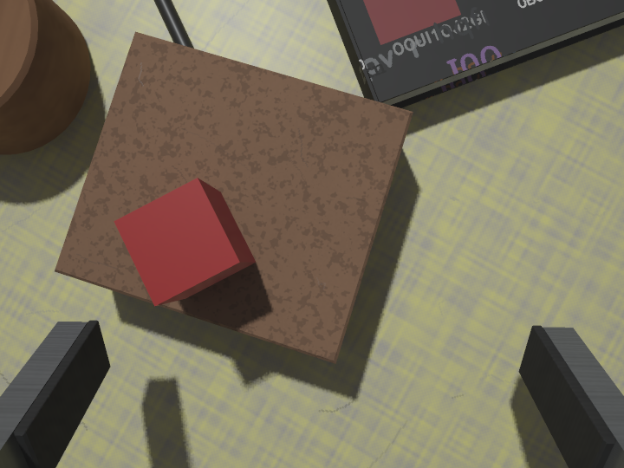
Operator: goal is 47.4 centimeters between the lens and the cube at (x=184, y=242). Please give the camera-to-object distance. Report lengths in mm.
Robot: 103 mm
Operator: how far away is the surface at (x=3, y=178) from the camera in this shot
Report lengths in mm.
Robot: 158 mm
